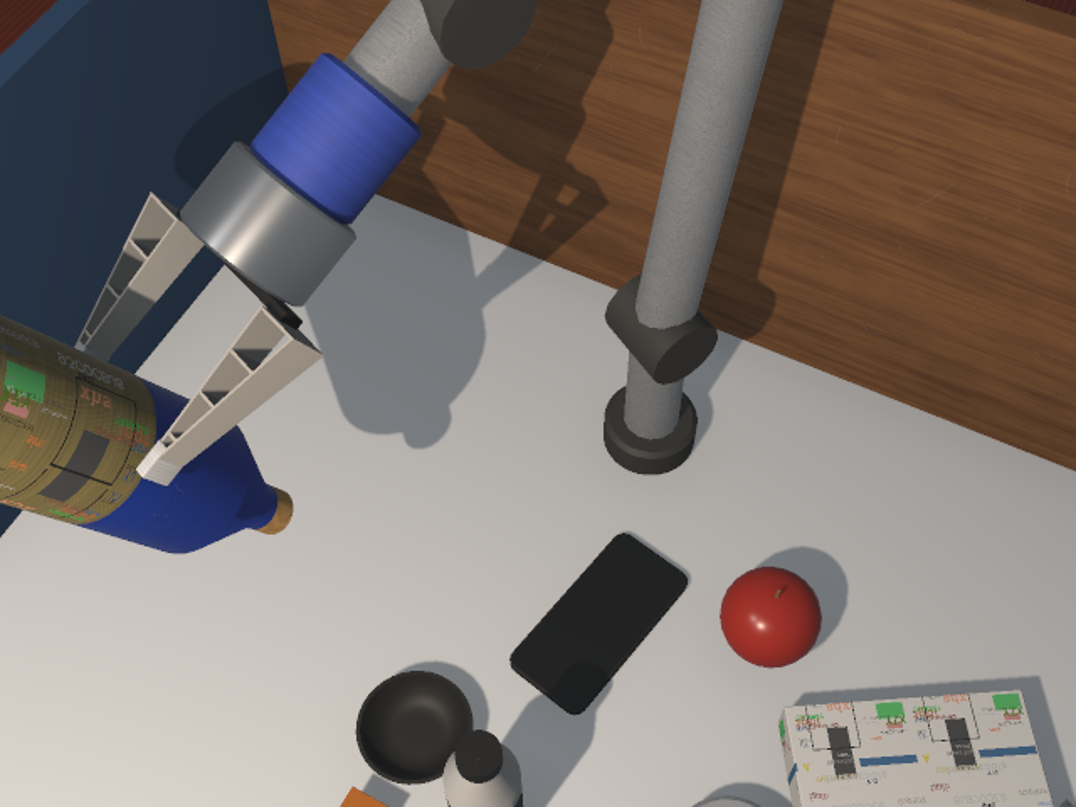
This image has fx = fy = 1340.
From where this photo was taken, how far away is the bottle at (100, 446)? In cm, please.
67.9
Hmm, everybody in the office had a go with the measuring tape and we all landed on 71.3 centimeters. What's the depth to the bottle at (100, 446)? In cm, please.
71.3
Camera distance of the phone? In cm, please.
109
